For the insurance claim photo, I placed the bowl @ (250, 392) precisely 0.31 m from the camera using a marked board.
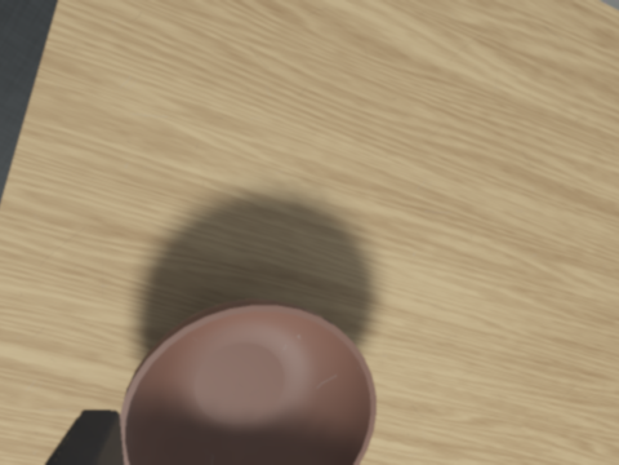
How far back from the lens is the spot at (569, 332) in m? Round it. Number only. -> 0.35
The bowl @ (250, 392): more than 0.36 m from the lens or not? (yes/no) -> No.
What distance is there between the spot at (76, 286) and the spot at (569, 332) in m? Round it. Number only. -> 0.23
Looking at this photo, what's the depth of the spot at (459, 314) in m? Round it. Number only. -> 0.33
